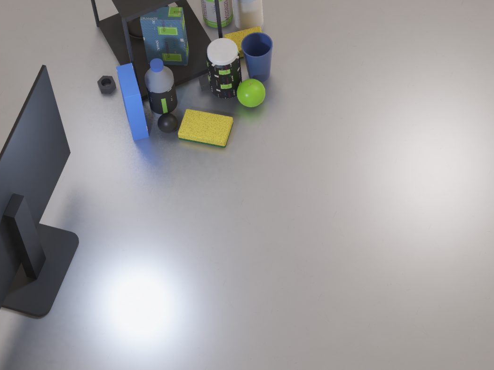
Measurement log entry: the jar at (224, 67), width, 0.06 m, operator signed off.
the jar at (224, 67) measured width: 0.06 m
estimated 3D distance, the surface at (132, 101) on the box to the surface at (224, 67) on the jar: 0.19 m
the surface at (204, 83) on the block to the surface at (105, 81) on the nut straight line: 0.19 m
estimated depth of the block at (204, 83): 2.86 m
